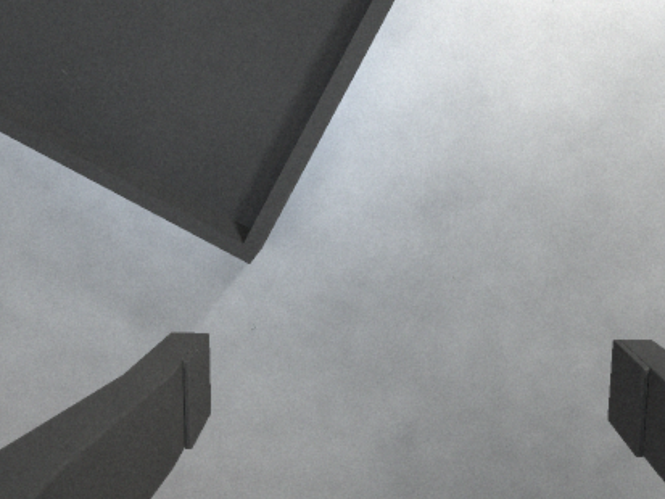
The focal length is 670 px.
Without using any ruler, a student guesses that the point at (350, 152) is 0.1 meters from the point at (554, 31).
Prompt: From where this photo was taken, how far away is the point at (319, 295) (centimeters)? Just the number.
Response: 28.8

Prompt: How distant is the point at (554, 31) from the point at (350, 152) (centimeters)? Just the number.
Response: 9.6

